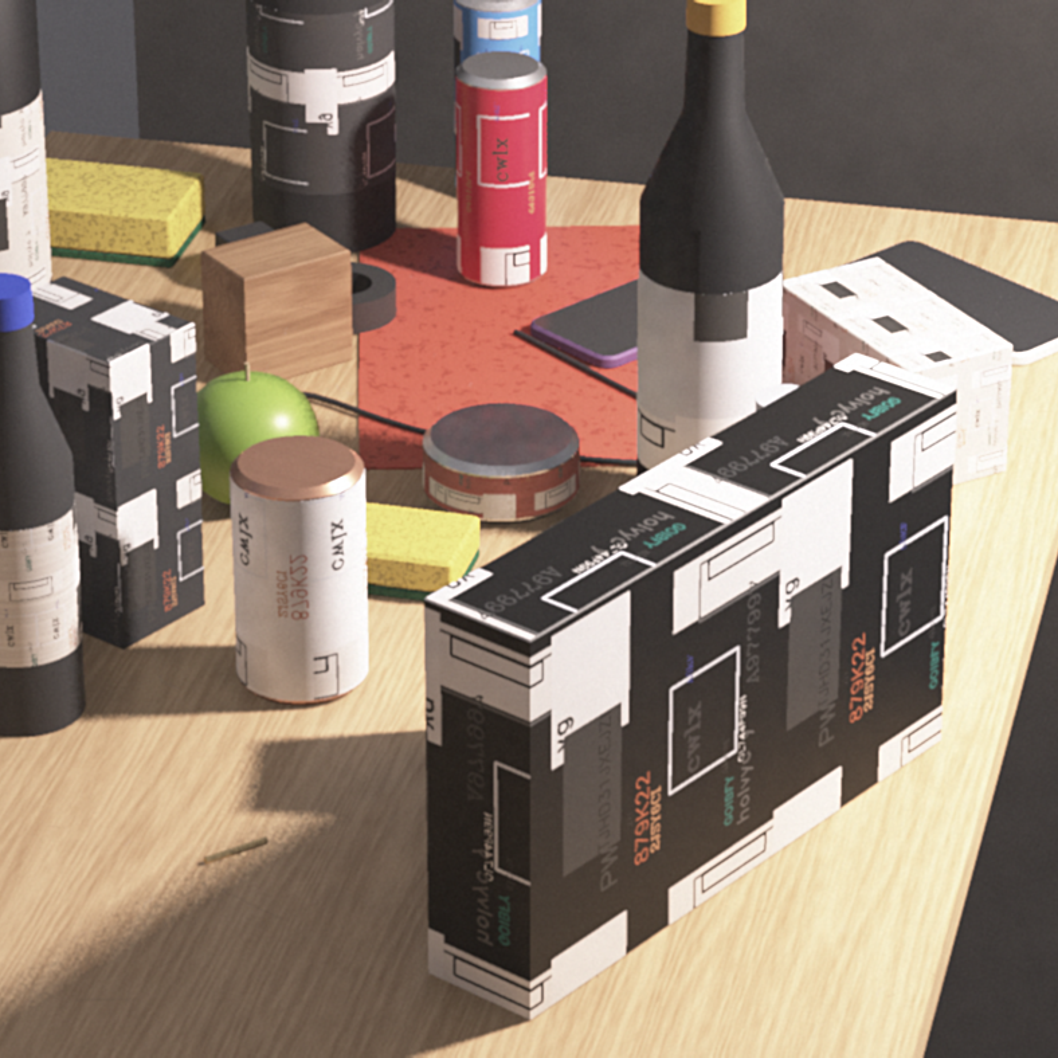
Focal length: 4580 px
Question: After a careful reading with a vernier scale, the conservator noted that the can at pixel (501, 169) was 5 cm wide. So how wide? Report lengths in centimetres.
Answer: The can at pixel (501, 169) measures 5 cm across.

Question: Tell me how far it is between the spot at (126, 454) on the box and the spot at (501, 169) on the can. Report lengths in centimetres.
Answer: The straight-line distance between the spot at (126, 454) on the box and the spot at (501, 169) on the can is 45 cm.

